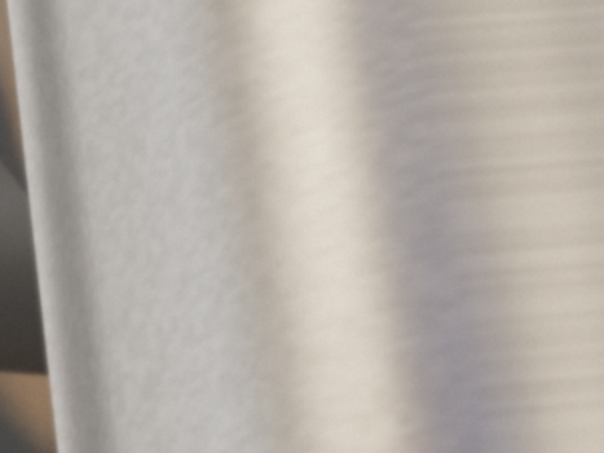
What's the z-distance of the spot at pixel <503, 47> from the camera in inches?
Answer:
12.3
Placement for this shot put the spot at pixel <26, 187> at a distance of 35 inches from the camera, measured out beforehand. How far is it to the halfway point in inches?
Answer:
17.5
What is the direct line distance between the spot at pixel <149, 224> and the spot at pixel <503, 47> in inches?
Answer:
1.4
